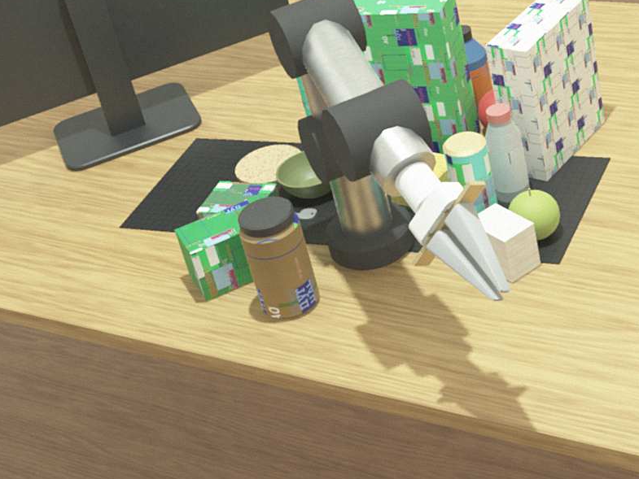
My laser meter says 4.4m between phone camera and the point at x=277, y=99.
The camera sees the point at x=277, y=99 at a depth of 4.4m.
